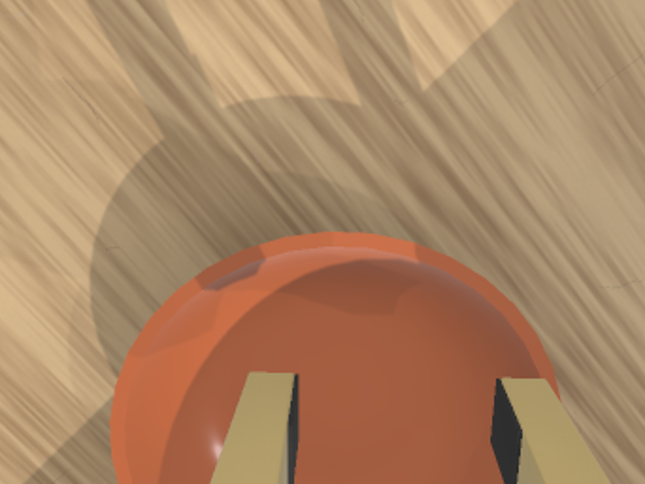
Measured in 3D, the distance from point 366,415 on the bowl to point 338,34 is 9cm.
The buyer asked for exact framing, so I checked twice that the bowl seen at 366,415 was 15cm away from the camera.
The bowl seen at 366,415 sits 15cm from the camera.
